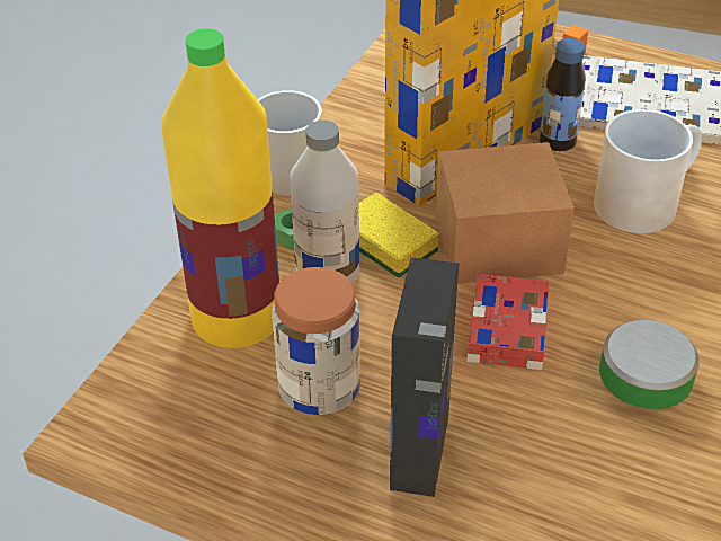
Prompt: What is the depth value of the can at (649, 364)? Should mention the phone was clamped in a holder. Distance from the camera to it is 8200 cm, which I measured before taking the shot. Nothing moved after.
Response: It looks closer to 103.4 cm, so I'd double-check that 8200 cm.

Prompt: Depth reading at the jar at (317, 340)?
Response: 96.9 cm

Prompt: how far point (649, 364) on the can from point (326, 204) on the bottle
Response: 32.5 cm

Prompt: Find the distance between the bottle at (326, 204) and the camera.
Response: 107.6 cm

